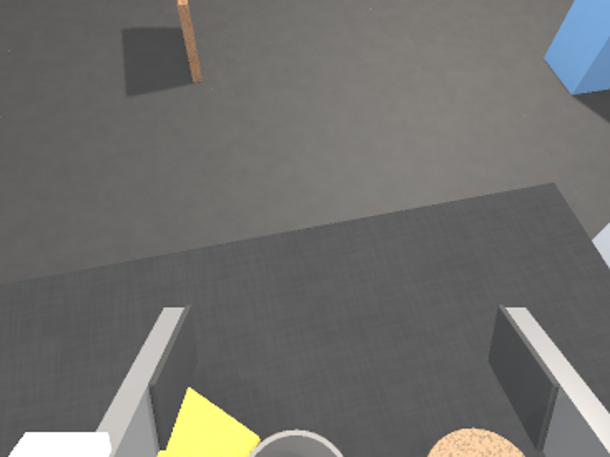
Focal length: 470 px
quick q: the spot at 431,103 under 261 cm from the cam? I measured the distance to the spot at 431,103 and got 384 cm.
nope
